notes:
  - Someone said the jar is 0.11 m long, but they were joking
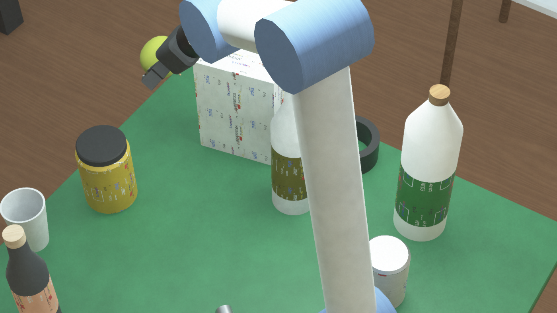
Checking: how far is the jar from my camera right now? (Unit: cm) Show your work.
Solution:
Physical span ≈ 15.4 cm
Endpoints: (97, 125), (113, 213)
Span in pixels = √((113 - 97)² + (213 - 125)²) = 89 px
Focal length ≈ 1010 px
Distance from the camera = focal length · physical span / span in pixels = 1010 · 15.4 / 89 = 174.8 cm
